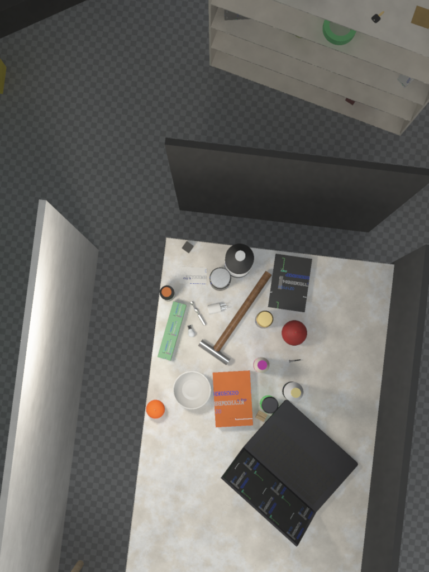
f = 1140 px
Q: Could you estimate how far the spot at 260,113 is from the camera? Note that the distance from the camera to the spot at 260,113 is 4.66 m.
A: 4.66 m
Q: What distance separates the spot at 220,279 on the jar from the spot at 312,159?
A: roughly 0.54 m
